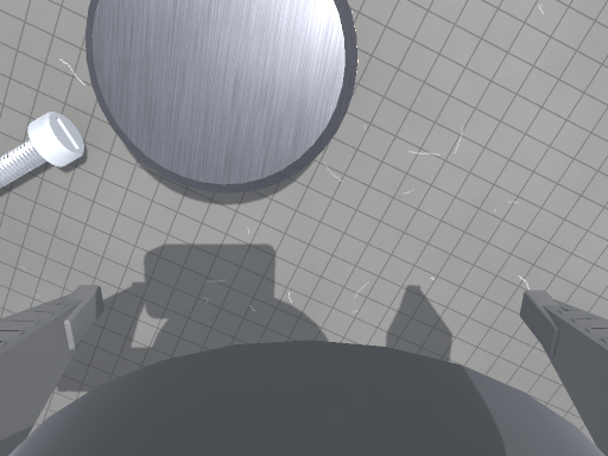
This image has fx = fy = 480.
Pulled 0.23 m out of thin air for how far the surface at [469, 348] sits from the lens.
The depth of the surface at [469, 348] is 0.214 m.
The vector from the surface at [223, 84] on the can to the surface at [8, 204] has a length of 0.116 m.
